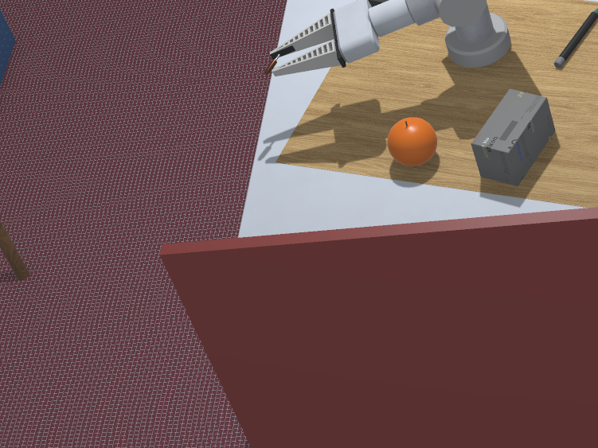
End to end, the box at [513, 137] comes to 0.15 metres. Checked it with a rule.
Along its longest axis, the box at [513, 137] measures 0.15 metres.
